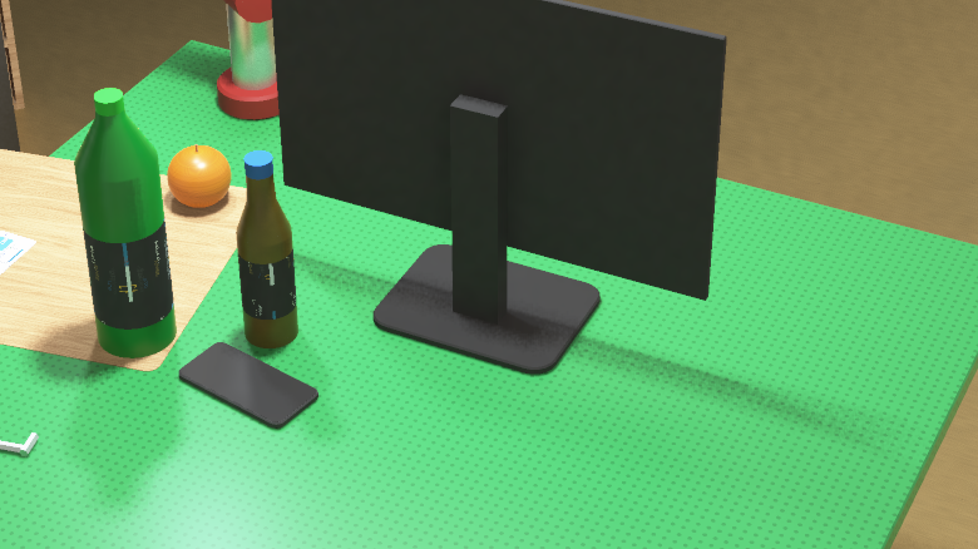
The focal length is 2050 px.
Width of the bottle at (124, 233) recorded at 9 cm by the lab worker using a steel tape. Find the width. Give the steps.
True span = 9.0 cm (as stated)
No estimate is needed, so the answer is 9.0 cm.
